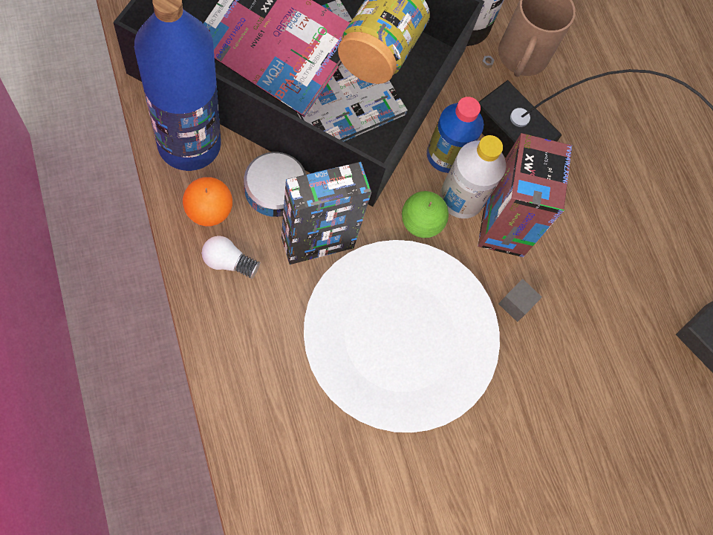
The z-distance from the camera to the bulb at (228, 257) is 107.1cm.
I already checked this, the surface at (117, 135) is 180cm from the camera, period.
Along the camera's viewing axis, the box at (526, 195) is 100.1cm out.
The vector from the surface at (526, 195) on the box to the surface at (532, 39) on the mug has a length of 28.5cm.
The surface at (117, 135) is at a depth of 180cm.
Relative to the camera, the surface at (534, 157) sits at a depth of 102cm.
